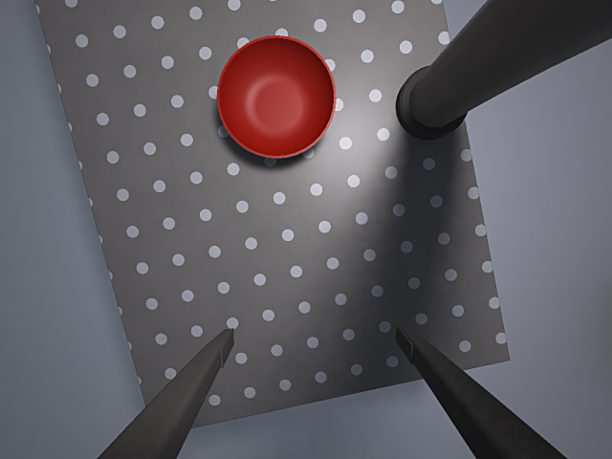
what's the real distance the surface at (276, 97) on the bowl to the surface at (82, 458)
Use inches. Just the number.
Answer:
59.1
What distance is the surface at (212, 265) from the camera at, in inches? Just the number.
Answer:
16.2
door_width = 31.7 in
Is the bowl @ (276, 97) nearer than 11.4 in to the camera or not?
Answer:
no
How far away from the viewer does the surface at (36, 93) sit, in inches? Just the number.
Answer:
40.5
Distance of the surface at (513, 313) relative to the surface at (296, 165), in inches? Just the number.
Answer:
42.8
